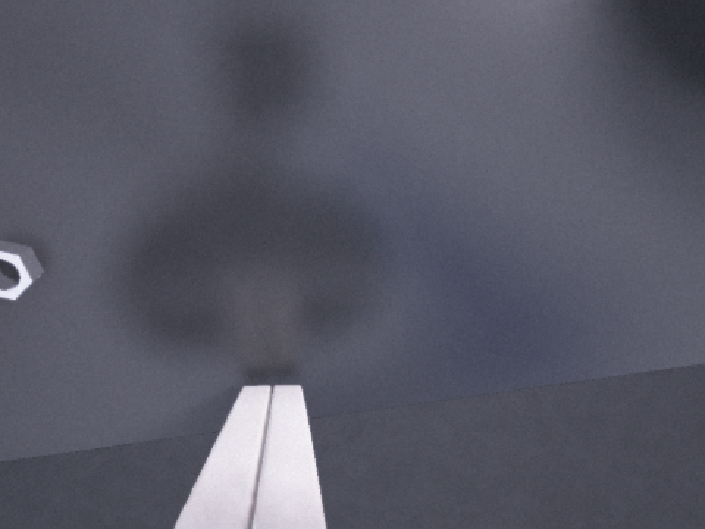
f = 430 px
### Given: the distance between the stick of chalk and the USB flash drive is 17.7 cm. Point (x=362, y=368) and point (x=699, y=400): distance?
157.7 cm.

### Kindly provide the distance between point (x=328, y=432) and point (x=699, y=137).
111.9 cm.

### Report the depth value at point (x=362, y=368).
10.8 cm.

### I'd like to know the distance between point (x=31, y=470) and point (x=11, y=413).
123.1 cm.

